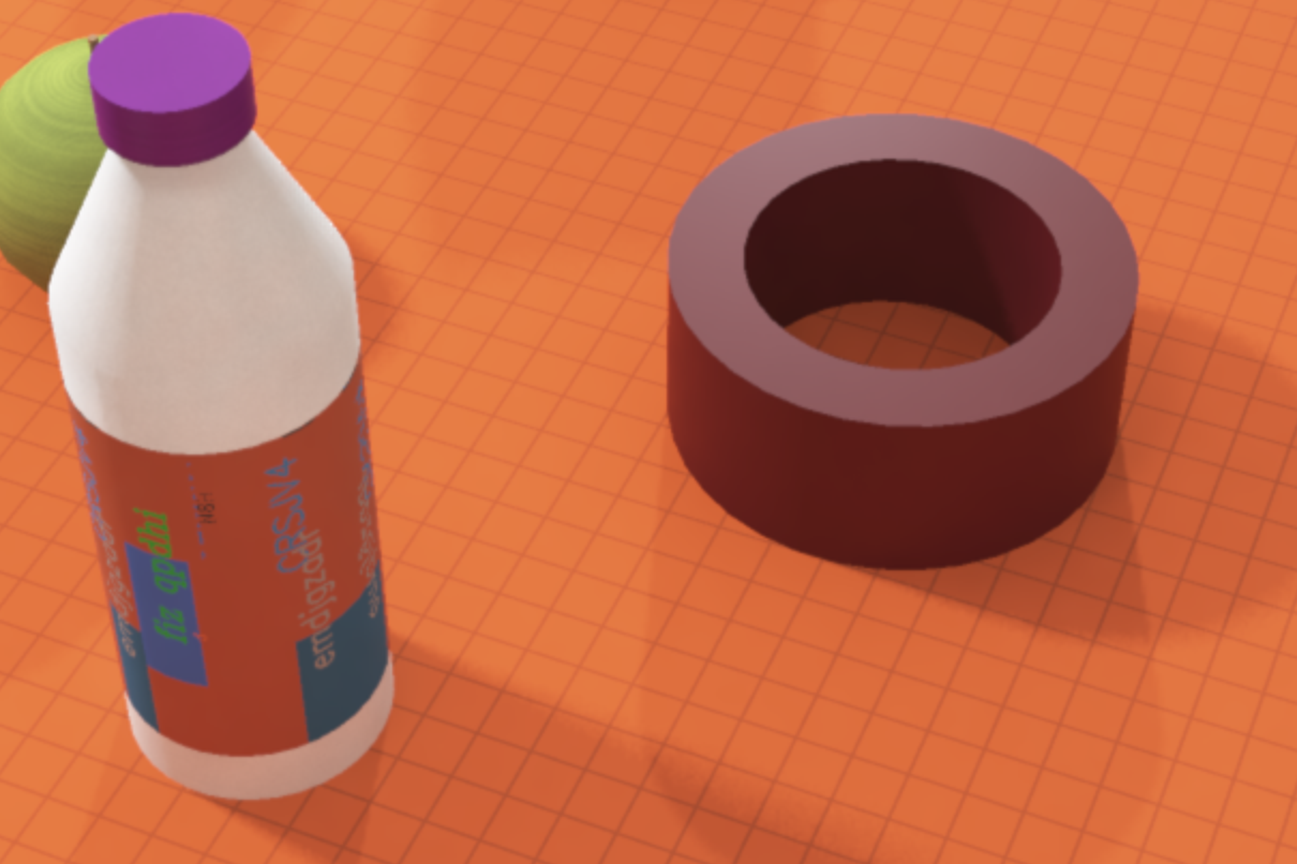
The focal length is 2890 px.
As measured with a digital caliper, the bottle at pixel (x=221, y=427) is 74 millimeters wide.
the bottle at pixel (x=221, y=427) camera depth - 709 millimeters
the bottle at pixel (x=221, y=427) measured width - 74 millimeters
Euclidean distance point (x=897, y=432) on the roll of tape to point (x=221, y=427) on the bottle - 214 millimeters
